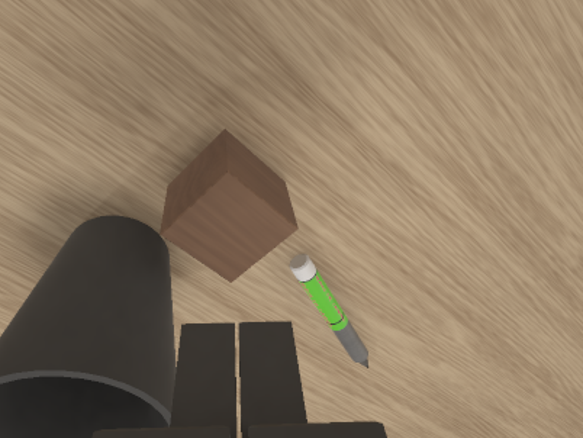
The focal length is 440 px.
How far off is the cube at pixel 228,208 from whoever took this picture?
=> about 17.6 centimeters
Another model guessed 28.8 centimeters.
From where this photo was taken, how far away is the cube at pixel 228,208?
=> about 17.6 centimeters
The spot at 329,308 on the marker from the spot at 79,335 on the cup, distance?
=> about 15.2 centimeters
